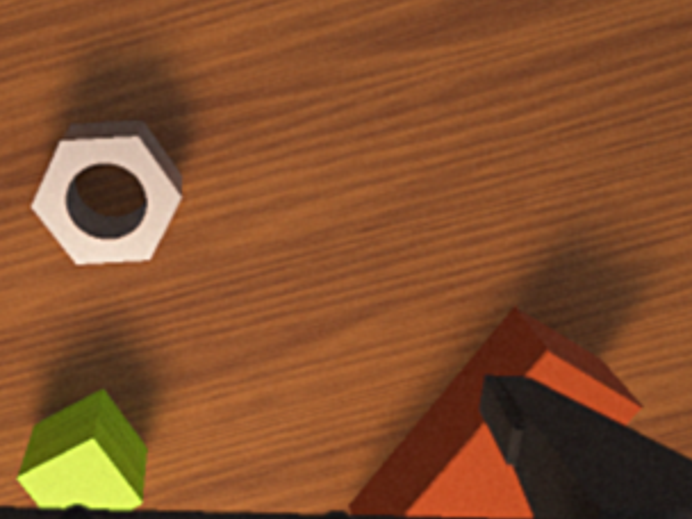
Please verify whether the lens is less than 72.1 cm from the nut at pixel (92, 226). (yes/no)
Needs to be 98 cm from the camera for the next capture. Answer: Yes
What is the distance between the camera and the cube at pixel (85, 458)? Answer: Somewhere near 26 cm.
